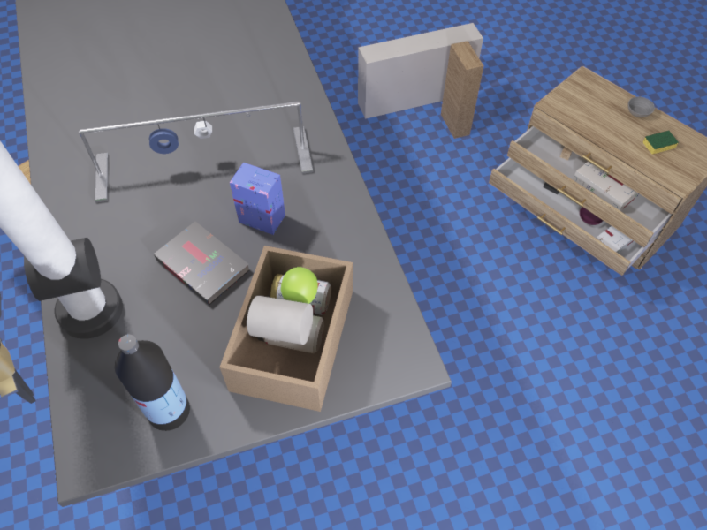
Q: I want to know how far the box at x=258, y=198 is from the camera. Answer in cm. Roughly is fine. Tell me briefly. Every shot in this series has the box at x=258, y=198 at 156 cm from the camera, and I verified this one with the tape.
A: In camera coordinates, the box at x=258, y=198 has a depth of 156 cm.
